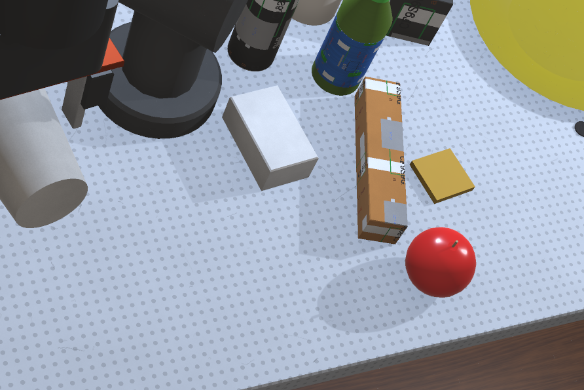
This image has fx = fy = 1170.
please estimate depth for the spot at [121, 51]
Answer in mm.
1192
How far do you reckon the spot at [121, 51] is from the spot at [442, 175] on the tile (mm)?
365
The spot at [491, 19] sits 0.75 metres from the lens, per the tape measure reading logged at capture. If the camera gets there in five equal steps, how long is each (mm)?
150
